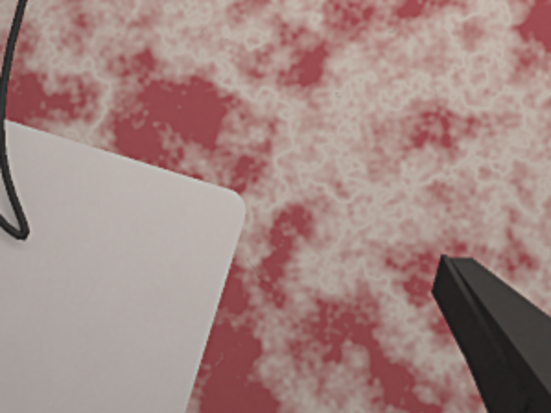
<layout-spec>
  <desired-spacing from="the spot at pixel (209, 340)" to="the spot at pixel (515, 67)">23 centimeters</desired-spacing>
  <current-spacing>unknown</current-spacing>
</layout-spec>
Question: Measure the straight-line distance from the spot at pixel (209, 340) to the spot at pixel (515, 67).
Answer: 21.9 centimeters

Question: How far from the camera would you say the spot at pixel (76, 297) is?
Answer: 35.3 centimeters

